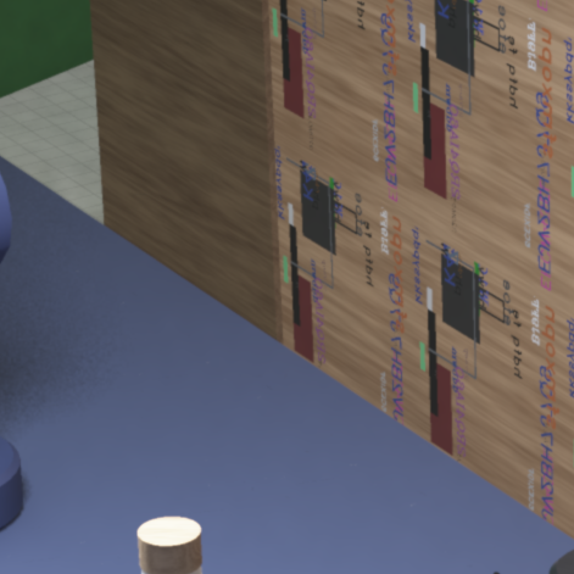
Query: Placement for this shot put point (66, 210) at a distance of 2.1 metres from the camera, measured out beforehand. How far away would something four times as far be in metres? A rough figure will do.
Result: 8.4 metres
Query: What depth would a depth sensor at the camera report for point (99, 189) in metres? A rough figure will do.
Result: 3.9 metres
